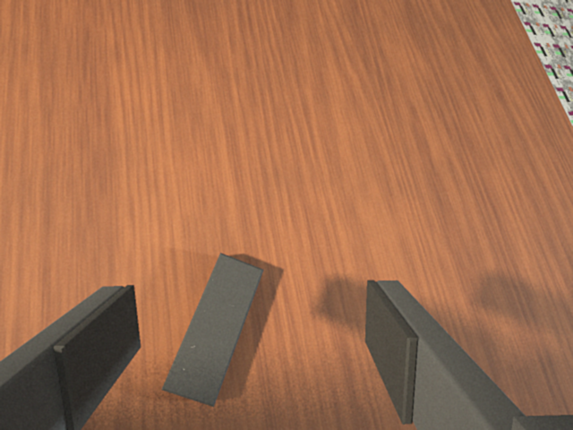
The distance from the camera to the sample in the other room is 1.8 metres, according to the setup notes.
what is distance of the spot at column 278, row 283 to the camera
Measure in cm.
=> 20 centimeters.
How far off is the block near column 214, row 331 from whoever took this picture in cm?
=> 16.9 centimeters.
